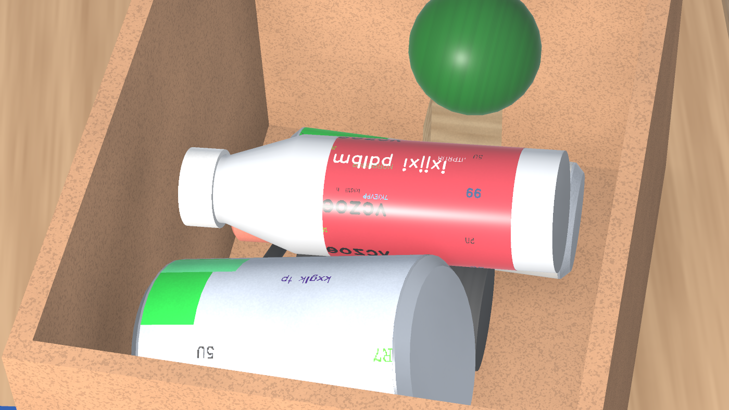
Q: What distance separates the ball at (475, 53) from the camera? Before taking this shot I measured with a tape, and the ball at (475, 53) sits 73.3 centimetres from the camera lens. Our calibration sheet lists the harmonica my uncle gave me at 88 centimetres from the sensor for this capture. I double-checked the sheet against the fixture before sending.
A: 73.3 centimetres
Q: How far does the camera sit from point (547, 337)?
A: About 79.1 centimetres
